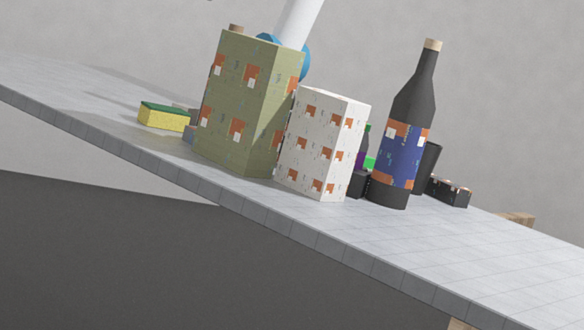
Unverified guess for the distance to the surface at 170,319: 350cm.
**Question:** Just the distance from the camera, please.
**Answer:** 276.4cm

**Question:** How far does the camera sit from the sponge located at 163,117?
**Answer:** 157.5cm

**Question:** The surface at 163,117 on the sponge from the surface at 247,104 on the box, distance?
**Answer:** 28.7cm

